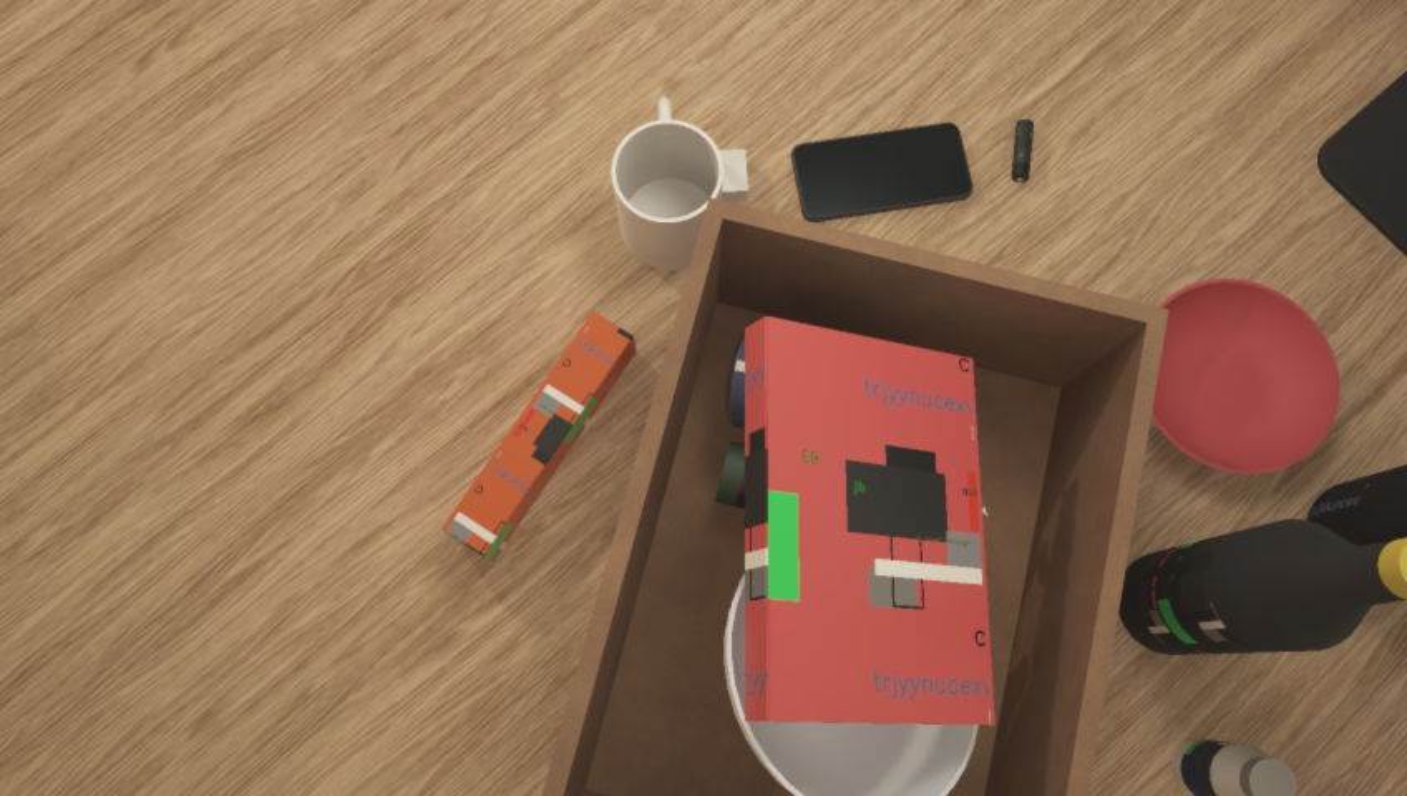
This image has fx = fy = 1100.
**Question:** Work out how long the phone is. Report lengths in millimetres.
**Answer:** 140

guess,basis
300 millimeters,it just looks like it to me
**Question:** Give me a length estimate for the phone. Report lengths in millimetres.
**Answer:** 140

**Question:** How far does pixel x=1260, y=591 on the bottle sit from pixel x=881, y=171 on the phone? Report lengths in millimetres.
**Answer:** 432

